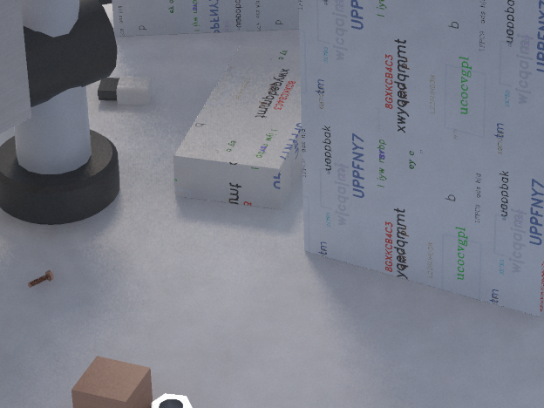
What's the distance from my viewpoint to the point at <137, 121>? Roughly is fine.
Approx. 188cm.
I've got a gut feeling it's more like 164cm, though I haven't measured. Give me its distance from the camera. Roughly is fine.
Approx. 188cm.
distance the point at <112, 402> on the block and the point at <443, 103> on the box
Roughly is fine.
Approx. 31cm.
